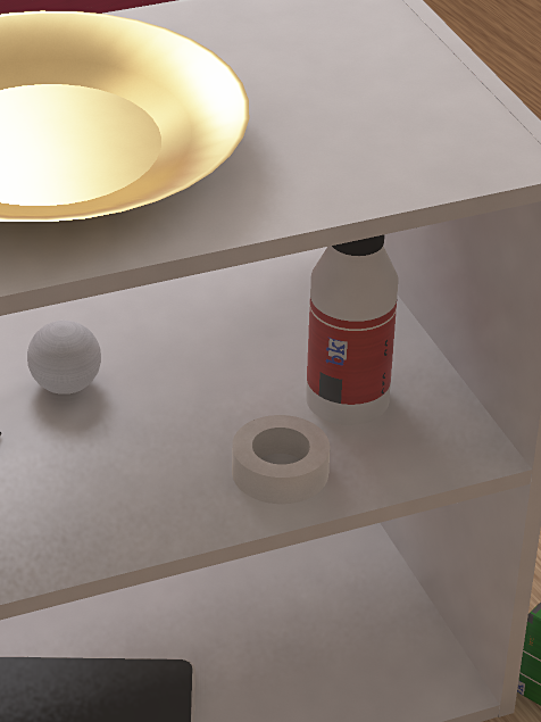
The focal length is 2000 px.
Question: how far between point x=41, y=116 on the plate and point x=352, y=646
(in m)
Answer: 0.426 m.

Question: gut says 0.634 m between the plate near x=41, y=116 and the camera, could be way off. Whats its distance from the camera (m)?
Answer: 1.031 m.

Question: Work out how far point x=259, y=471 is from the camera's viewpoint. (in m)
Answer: 1.082 m.

